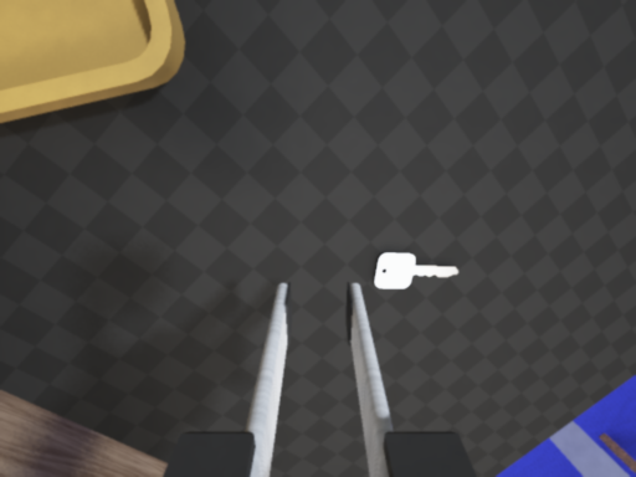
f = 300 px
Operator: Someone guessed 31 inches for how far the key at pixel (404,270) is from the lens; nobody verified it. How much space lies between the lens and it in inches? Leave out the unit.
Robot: 8
